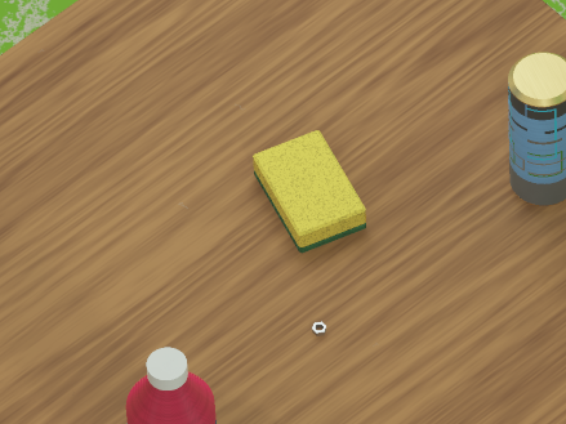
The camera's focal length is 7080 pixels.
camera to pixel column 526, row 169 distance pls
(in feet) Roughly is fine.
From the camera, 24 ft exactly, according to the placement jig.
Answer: 24 ft
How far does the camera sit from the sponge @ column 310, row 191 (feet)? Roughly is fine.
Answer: approx. 24 ft
